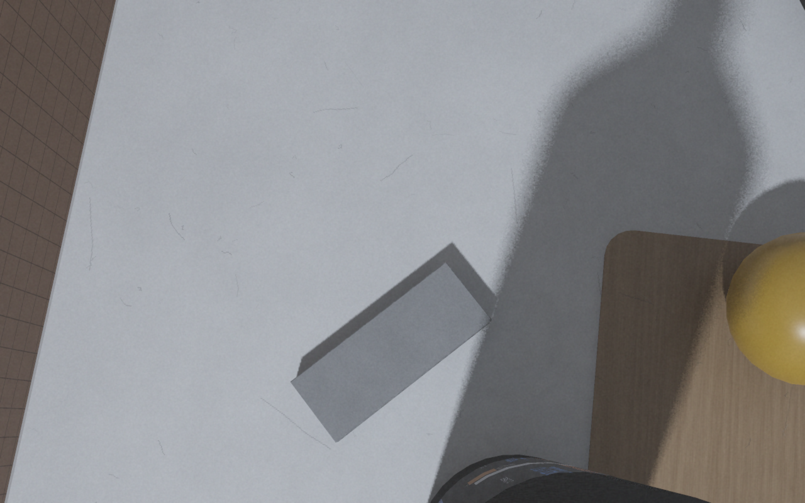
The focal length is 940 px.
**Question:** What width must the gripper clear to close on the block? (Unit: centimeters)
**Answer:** 3.3

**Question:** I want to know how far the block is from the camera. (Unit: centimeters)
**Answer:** 41.1

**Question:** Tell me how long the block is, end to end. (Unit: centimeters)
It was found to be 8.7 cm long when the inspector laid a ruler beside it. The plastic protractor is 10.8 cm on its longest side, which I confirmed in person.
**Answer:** 8.7

